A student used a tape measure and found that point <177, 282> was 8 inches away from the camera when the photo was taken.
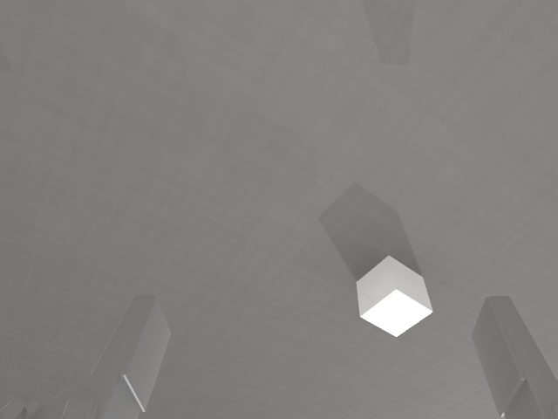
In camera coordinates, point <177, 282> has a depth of 8 inches.
